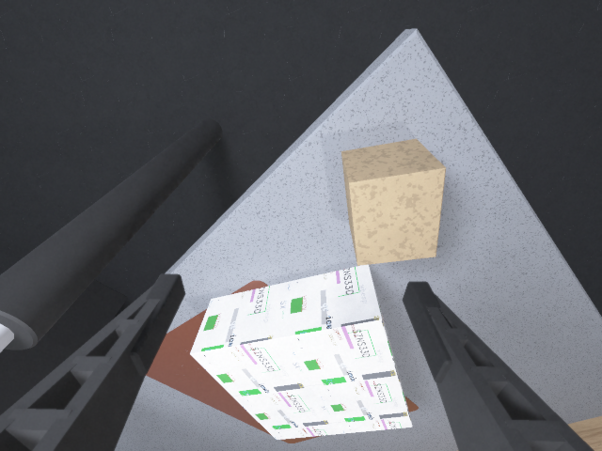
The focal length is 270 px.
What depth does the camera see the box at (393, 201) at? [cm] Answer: 17.5 cm
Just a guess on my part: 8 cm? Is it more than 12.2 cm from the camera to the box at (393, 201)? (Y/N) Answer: Y
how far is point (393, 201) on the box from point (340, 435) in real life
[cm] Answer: 56.1 cm
